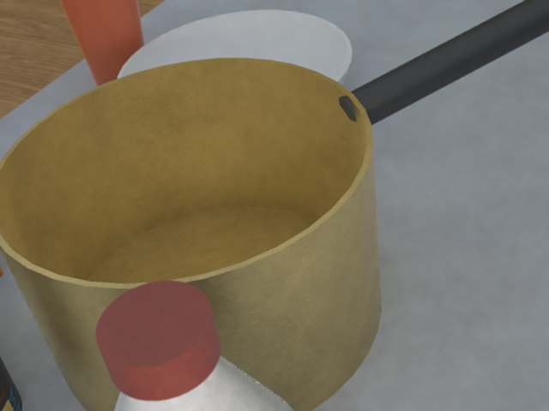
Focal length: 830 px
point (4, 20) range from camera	2681 mm
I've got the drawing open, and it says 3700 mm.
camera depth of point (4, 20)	3700 mm
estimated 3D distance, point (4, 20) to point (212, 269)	3310 mm
